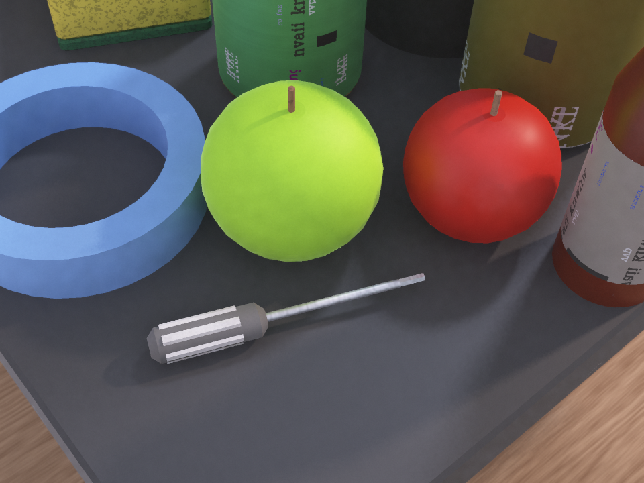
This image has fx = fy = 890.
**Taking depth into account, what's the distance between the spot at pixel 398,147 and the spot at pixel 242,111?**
approximately 10cm

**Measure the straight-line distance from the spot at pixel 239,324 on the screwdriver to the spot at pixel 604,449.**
approximately 75cm

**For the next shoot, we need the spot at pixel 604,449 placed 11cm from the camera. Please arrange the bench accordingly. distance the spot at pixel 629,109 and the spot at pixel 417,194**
approximately 9cm

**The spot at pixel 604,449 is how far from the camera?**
approximately 96cm

